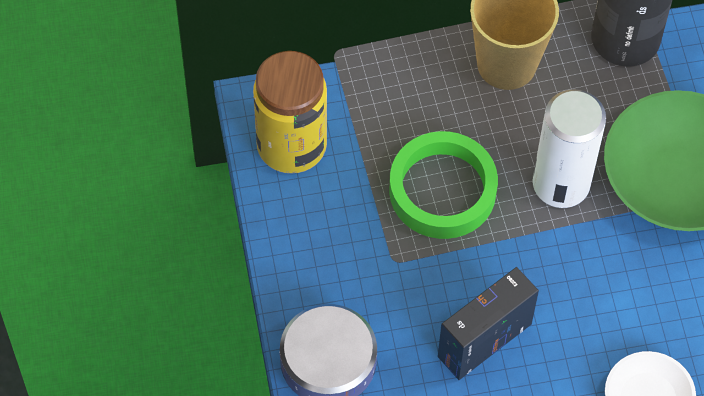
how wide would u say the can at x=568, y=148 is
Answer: It's about 0.05 meters across.
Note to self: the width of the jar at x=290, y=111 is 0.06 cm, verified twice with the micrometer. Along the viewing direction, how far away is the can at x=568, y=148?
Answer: It's about 1.86 meters away.
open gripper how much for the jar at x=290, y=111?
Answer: That 0.06 cm doesn't fit this picture. I'd estimate 0.06 meters.
